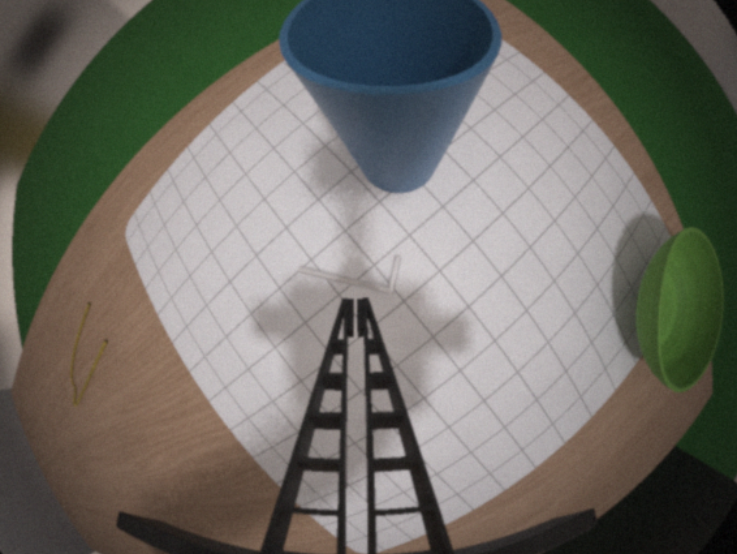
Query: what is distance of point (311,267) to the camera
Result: Point (311,267) is at a depth of 17.6 cm.
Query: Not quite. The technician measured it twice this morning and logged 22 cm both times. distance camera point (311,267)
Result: The camera is separated from point (311,267) by 22 cm.
